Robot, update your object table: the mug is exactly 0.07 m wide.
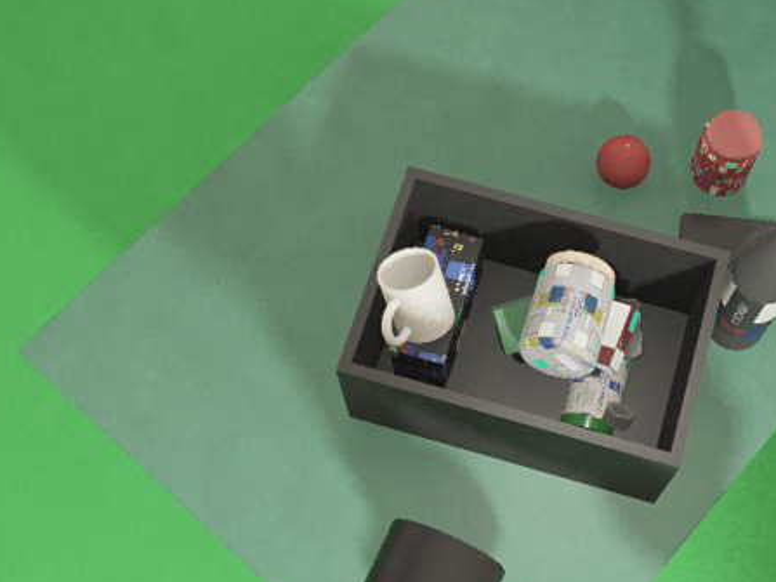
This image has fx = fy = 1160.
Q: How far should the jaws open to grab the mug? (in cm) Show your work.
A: Actual size = 7.0 cm (from the question)
There's nothing to calculate: the width is 7.0 cm.
